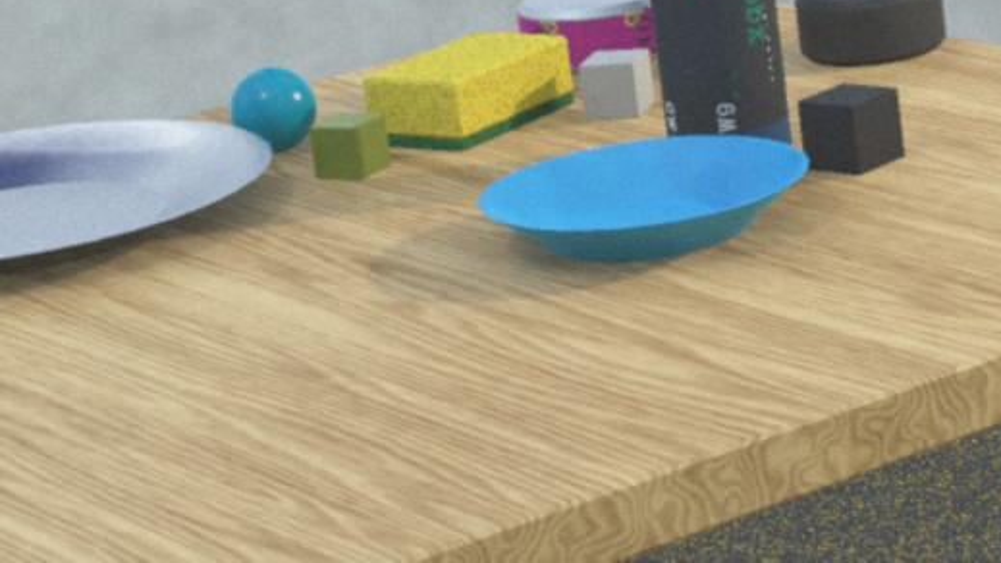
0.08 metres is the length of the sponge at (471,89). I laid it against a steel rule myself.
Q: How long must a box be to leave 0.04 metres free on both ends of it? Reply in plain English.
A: That would be 0.16 metres.
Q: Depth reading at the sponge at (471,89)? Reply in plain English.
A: 1.68 metres.
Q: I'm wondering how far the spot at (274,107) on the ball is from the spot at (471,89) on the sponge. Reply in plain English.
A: Straight line: 0.08 metres.
